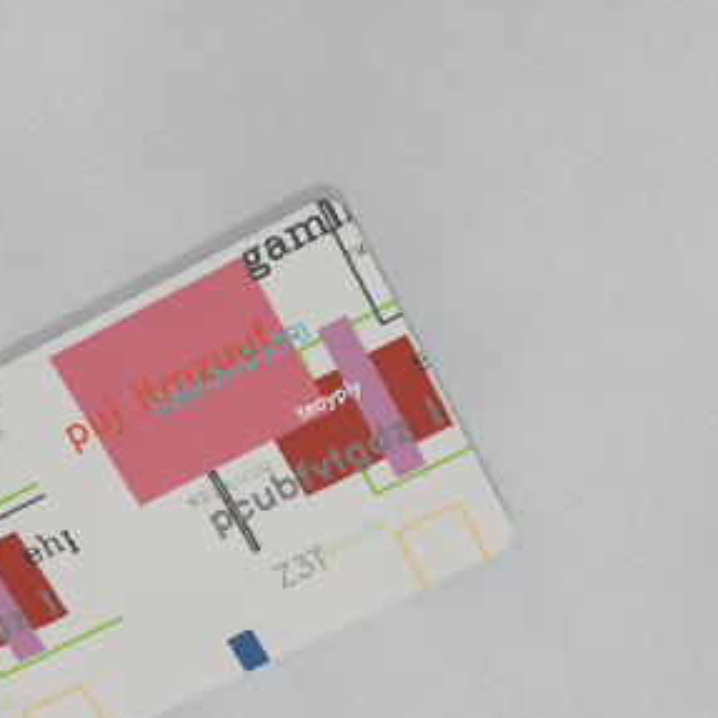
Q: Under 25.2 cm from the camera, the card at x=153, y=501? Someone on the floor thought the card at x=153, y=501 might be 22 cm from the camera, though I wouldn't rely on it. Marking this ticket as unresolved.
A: Yes.
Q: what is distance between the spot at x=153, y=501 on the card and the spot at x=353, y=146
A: The straight-line distance between the spot at x=153, y=501 on the card and the spot at x=353, y=146 is 5.4 cm.
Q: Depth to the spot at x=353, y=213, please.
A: The distance between the lens and the spot at x=353, y=213 is 15 cm.
